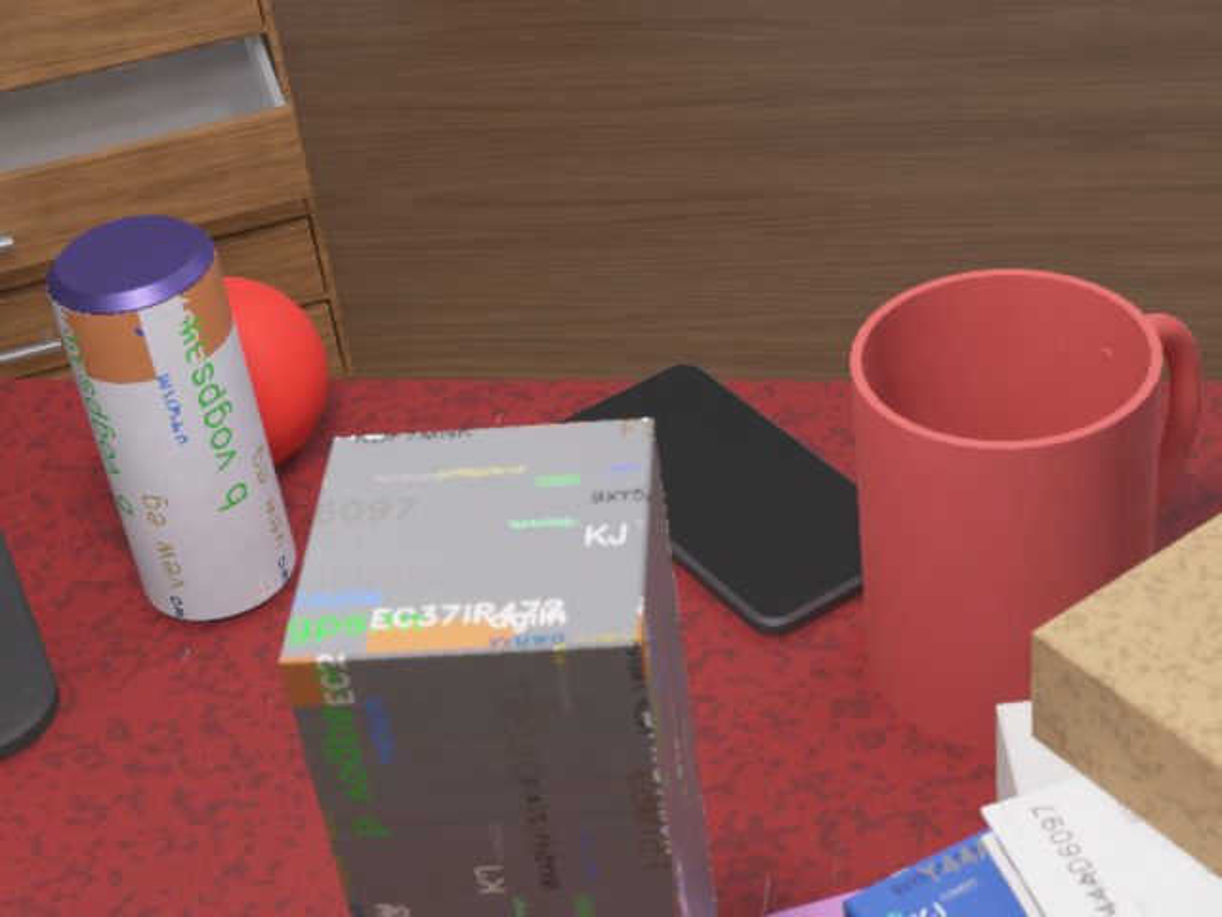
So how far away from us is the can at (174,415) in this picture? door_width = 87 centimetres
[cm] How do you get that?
True span ≈ 5.1 cm
Edges: (97, 443), (252, 394)
Span in the image = √((252 − 97)² + (443 − 394)²) = 163 px
Focal length ≈ 2190 px
Depth = focal length × true span / span in the image = 2190 × 5.1 / 163 = 68.5 cm
